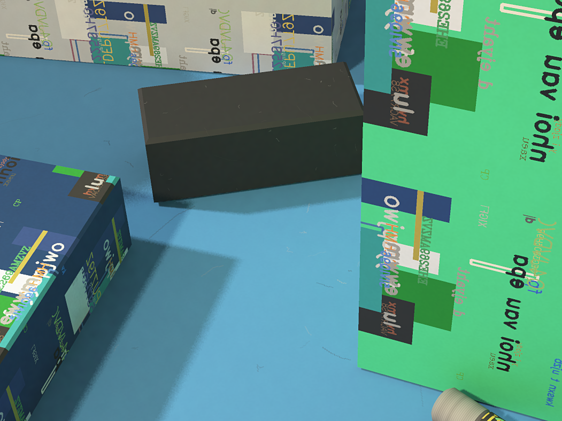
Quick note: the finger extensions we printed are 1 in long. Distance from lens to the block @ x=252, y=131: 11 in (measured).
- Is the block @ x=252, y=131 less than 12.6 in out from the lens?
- Yes
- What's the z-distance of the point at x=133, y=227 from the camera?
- 11.2 in
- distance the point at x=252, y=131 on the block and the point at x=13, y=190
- 2.4 in
